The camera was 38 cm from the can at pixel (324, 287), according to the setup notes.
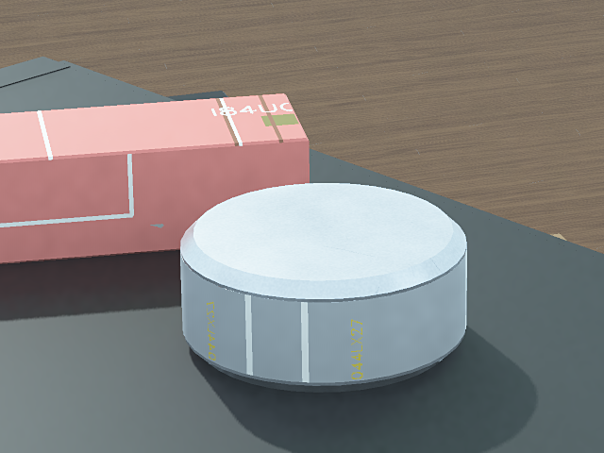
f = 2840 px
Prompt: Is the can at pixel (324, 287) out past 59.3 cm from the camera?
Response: no

